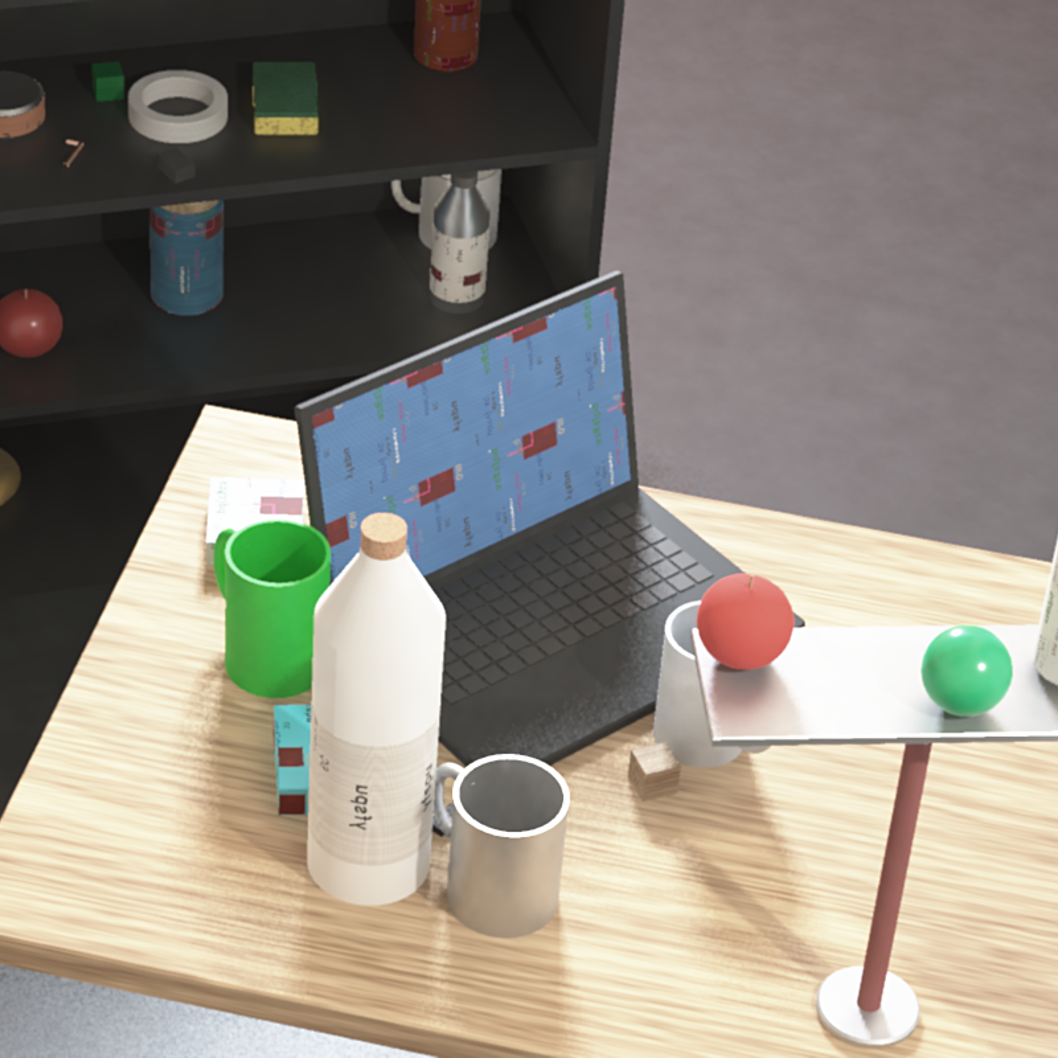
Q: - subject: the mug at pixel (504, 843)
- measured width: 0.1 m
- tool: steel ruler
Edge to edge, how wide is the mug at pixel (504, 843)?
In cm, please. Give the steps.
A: Real size ≈ 10.0 cm, as given
So the width is 10.0 cm.
